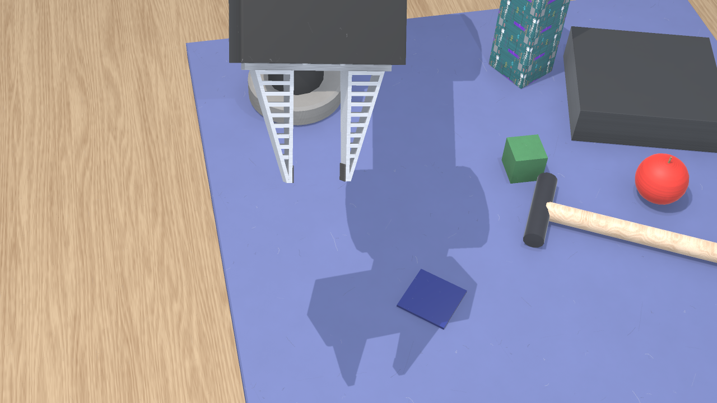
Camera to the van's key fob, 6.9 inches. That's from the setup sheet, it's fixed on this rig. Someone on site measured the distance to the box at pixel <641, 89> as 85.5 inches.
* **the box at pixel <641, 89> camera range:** 85.5 inches.
